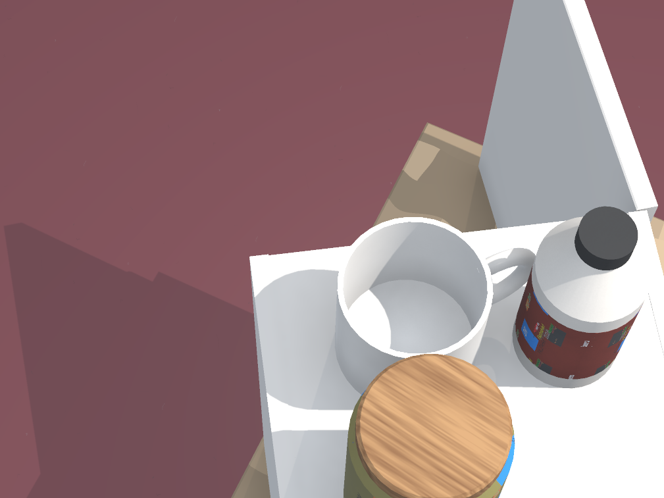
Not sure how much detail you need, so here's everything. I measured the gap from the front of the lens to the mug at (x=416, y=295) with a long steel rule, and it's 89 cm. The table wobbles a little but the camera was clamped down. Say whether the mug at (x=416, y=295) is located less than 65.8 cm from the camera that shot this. no
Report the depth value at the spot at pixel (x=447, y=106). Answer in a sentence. Seen from the camera, the spot at pixel (x=447, y=106) lies at a depth of 215.1 cm.
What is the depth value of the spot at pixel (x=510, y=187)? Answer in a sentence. Along the camera's viewing axis, the spot at pixel (x=510, y=187) is 123.5 cm out.
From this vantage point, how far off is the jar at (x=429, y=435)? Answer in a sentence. Seen from the camera, the jar at (x=429, y=435) lies at a depth of 72.5 cm.
